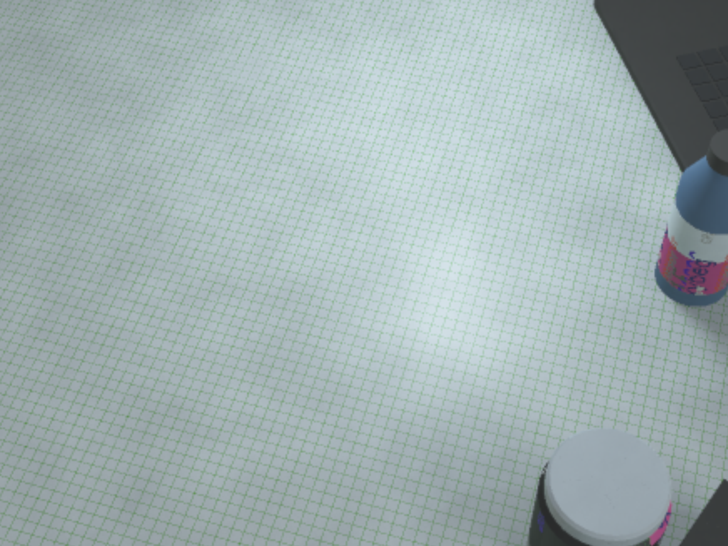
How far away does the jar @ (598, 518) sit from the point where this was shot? 68.8 cm
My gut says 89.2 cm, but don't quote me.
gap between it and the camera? 68.8 cm
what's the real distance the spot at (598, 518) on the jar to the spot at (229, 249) 37.4 cm
